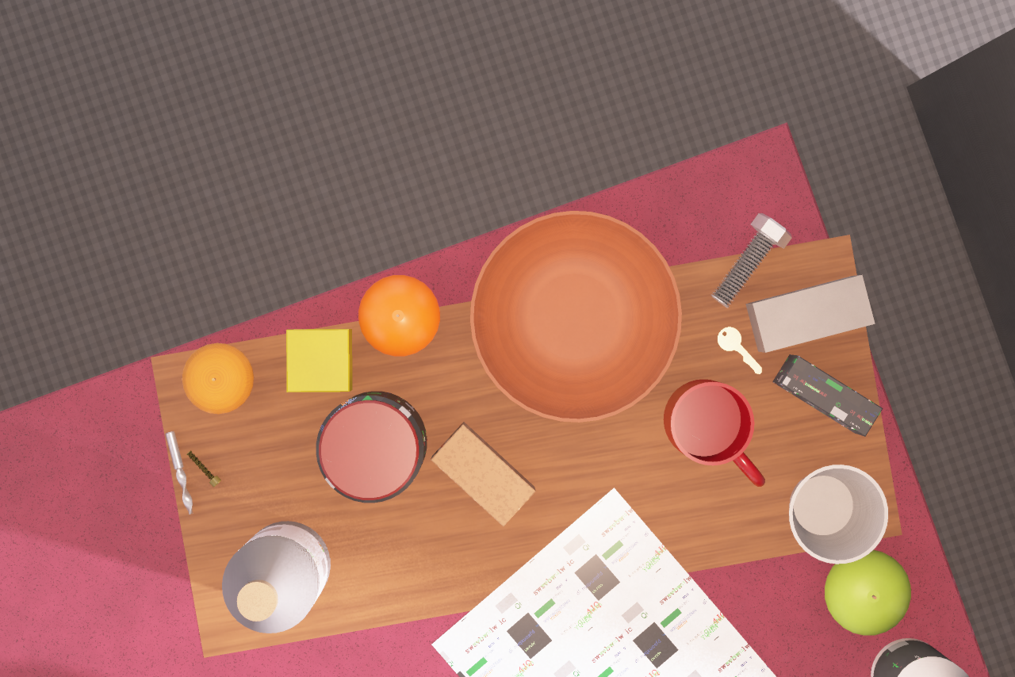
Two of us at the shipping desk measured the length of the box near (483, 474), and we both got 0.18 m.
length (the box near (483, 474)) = 0.18 m.
